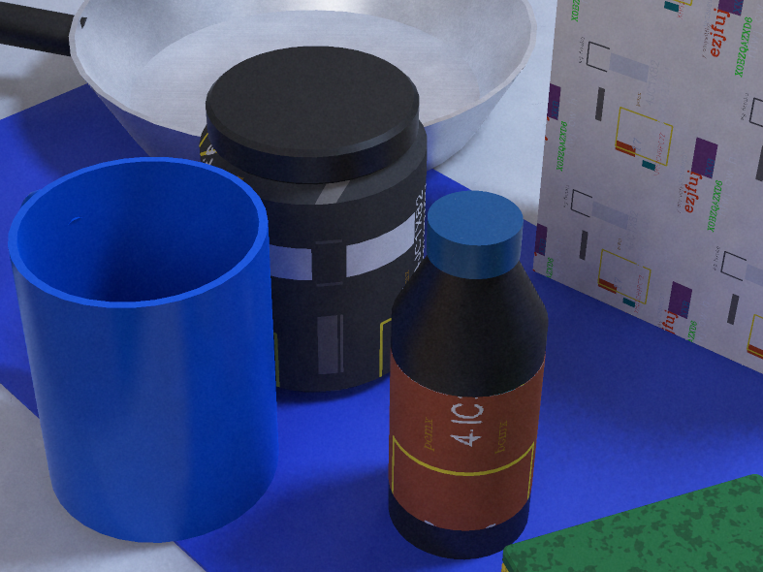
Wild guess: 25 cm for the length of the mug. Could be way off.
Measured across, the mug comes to 8 cm.
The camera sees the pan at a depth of 84 cm.
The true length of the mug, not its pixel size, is 14 cm.
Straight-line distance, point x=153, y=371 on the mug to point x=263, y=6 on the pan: 41 cm.
